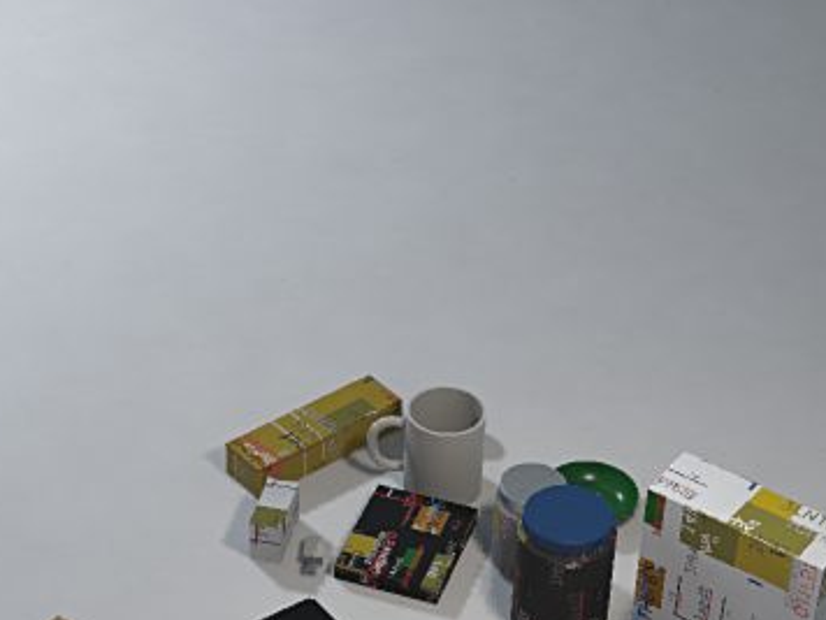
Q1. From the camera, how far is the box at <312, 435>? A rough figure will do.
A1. 2.2 m.

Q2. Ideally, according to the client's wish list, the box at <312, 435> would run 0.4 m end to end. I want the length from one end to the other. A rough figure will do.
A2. 0.2 m.

